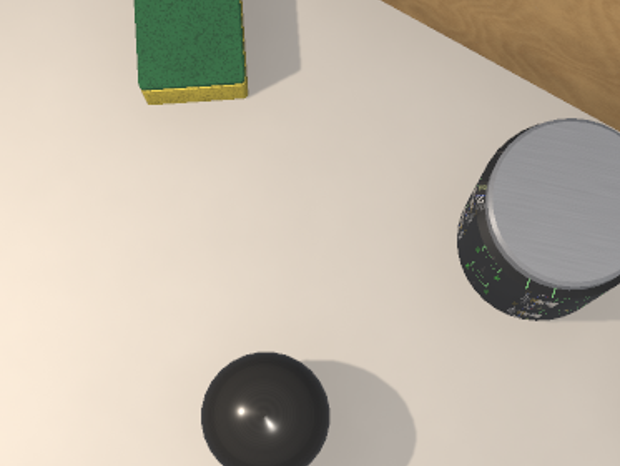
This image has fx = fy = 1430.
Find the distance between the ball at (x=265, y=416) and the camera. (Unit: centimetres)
70.5 cm.
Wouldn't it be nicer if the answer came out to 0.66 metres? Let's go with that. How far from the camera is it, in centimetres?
70.5 cm.
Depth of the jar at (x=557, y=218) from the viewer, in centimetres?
66.3 cm.
